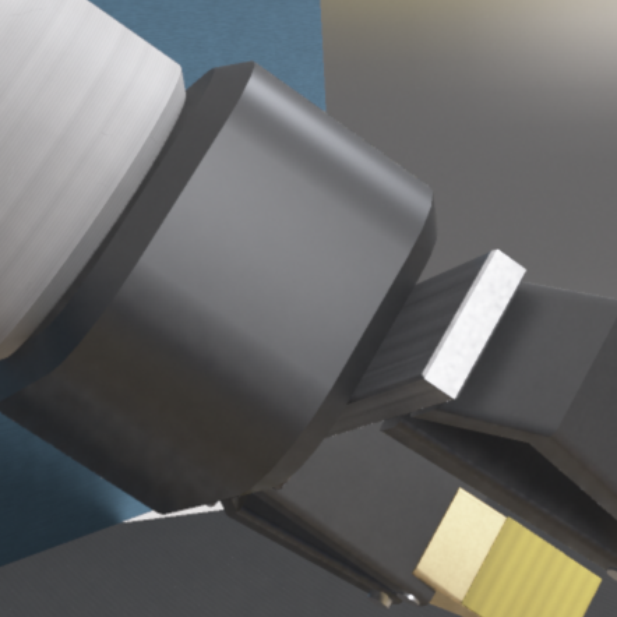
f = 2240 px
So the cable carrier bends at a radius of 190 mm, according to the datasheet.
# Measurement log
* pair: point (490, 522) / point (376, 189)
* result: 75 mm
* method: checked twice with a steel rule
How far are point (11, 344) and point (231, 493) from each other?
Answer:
I get 30 mm.
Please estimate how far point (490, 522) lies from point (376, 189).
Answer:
Using the given value, 75 mm.
